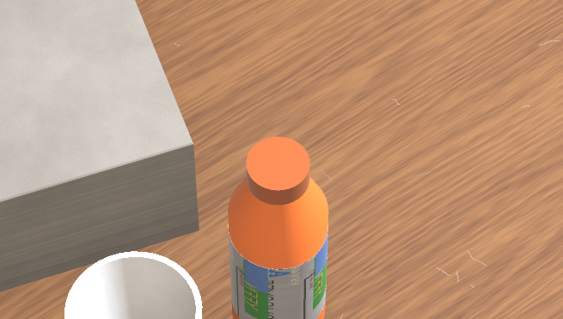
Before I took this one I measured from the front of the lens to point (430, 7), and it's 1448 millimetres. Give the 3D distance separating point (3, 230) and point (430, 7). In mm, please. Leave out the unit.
366
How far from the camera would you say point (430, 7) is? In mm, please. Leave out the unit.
1448
